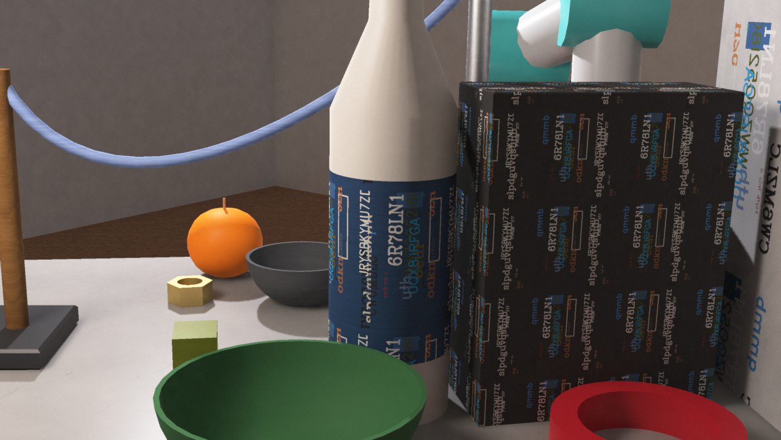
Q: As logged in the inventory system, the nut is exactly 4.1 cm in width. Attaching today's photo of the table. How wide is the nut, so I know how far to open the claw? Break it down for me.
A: Actual size ≈ 4.1 cm (from the question)
There's nothing to calculate: the width is 4.1 cm.
